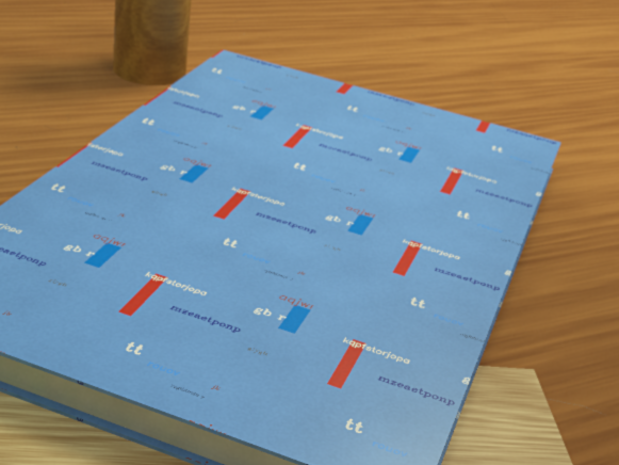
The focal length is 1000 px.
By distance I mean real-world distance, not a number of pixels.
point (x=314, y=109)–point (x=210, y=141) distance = 46 mm.
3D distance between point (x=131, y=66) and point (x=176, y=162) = 83 mm.
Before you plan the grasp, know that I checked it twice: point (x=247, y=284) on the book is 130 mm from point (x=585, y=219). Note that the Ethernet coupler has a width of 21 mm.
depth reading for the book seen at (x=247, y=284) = 241 mm.
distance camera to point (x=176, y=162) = 289 mm.
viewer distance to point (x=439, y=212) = 285 mm.
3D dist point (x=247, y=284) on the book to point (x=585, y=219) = 130 mm.
